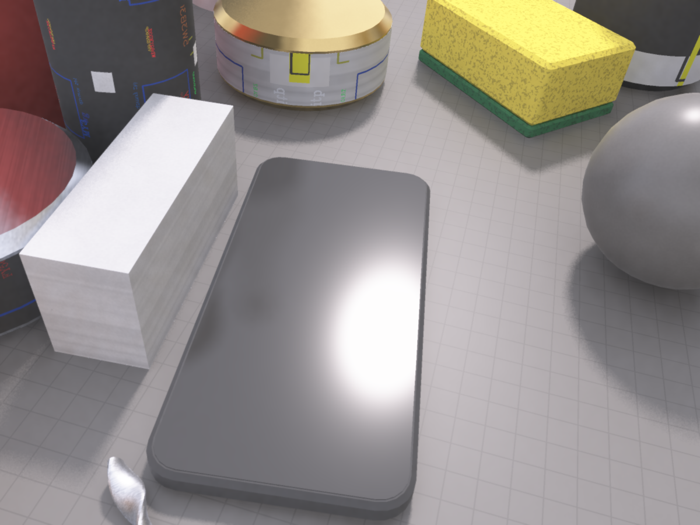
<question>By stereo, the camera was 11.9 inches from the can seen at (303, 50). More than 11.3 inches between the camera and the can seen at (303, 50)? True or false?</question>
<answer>true</answer>
